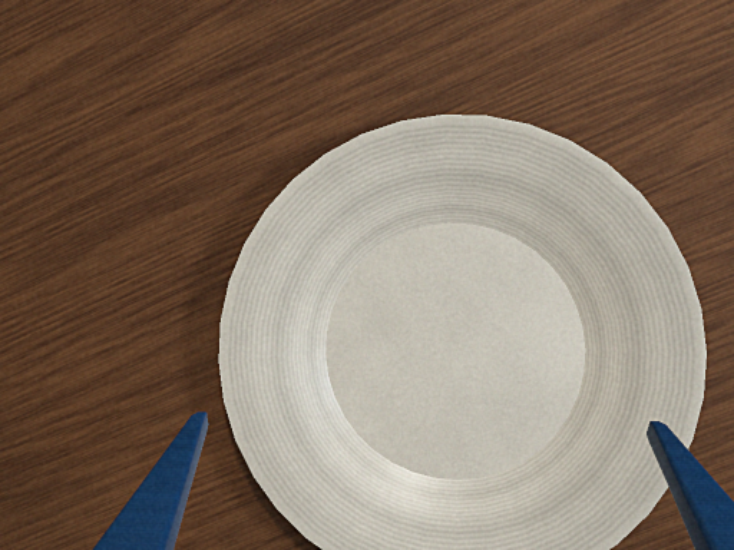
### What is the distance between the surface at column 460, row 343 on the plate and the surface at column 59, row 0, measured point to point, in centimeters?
Around 19.7 cm, point to point.

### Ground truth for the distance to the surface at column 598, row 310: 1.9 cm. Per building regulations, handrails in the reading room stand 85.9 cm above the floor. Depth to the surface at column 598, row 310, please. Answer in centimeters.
1.9 cm can't be right. It looks like about 24.5 cm.

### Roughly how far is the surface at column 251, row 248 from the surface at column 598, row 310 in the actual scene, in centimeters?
I'd say 11.9 cm.

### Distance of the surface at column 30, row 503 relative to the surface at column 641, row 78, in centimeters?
~27.4 cm

